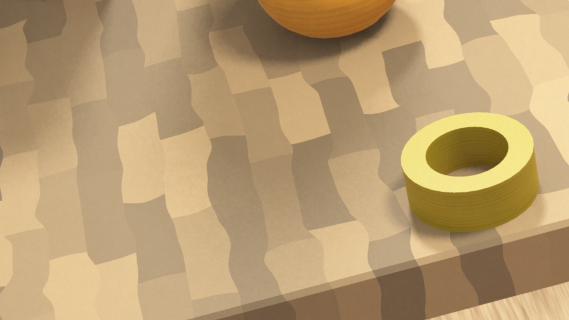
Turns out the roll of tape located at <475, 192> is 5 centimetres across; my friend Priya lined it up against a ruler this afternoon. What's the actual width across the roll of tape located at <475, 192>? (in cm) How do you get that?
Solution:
True size = 5.0 cm, as given
No estimate is needed, so the answer is 5.0 cm.
